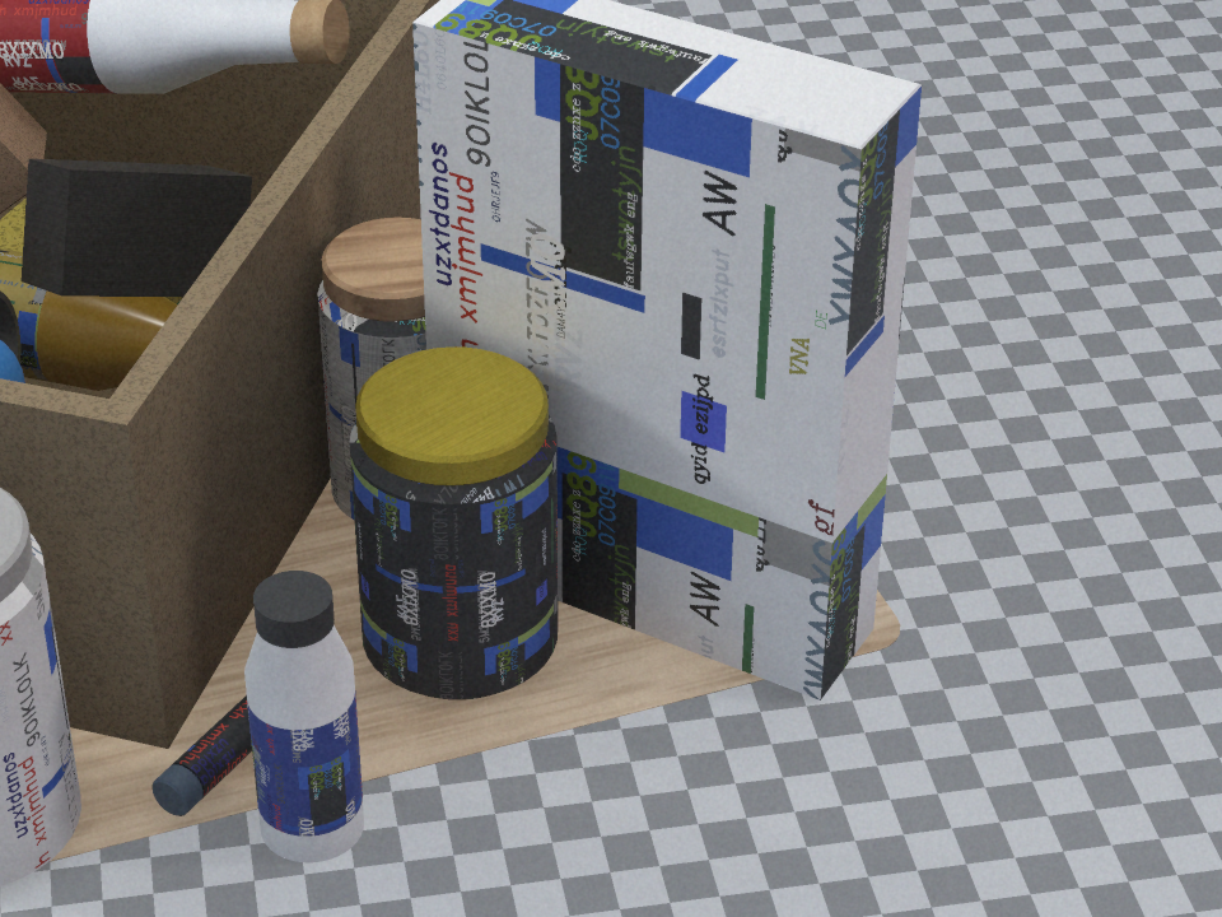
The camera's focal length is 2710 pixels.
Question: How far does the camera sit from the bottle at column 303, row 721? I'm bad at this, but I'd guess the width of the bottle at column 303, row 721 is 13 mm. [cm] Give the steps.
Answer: Physical span ≈ 4.1 cm
Edge pixels: (249, 720), (355, 712)
Span in pixels = √((355 - 249)² + (720 - 712)²) = 106 px
Depth = focal length · physical span / span in pixels = 2710 · 4.1 / 106 = 104.8 cm
